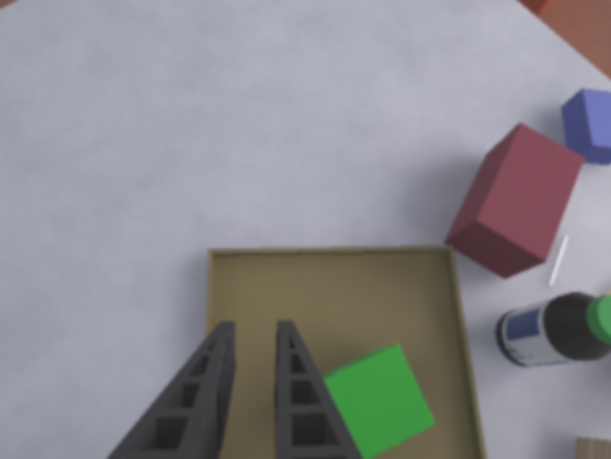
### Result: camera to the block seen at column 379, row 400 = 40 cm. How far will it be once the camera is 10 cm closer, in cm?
30 cm.

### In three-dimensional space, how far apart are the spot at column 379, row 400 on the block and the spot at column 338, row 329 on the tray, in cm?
10.3 cm.

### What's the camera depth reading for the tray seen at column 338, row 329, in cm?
49.6 cm.

